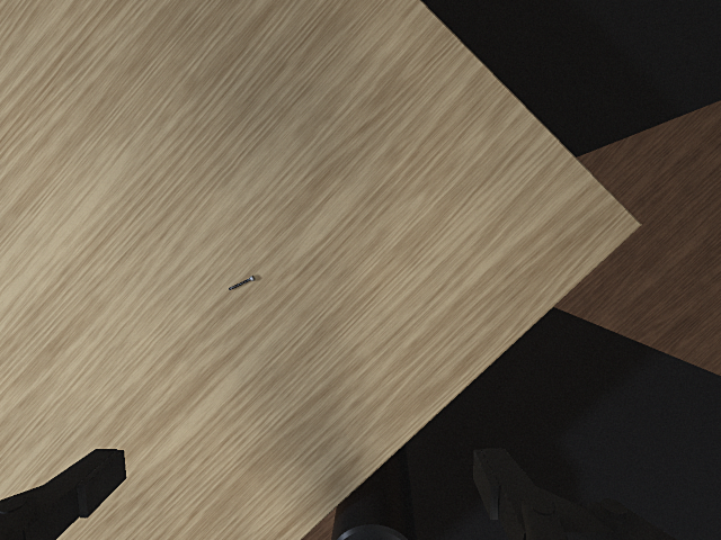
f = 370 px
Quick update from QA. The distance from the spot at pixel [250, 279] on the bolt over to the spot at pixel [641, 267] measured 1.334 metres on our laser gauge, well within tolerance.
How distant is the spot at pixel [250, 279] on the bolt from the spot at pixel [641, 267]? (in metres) 1.334
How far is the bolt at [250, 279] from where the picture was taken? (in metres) 0.347
